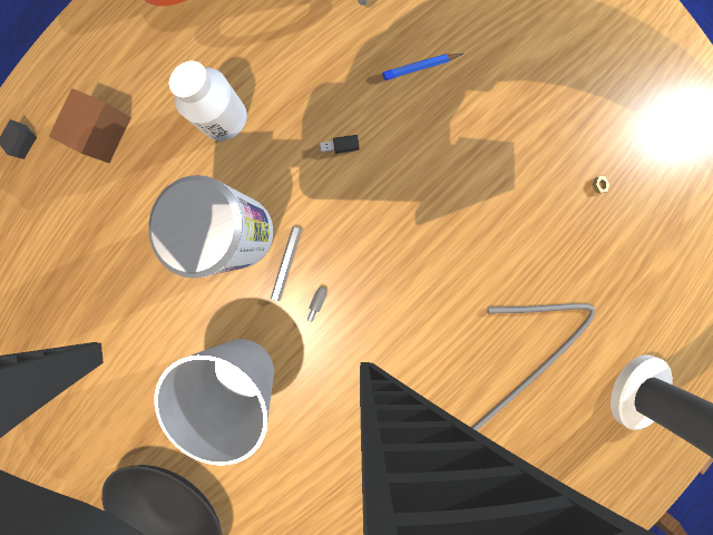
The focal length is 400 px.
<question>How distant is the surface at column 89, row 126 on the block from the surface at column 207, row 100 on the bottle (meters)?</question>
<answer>about 0.134m</answer>
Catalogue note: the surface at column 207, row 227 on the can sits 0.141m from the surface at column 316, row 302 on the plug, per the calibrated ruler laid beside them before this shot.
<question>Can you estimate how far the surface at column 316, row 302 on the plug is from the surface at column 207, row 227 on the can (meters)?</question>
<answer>0.141m</answer>
